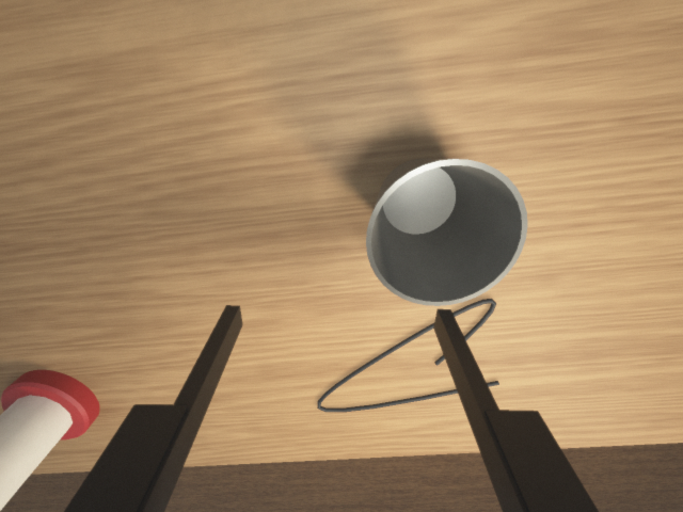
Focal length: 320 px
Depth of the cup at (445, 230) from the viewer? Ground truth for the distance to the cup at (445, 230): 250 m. It looks closer to 250 mm, so I'd double-check that 250 m.
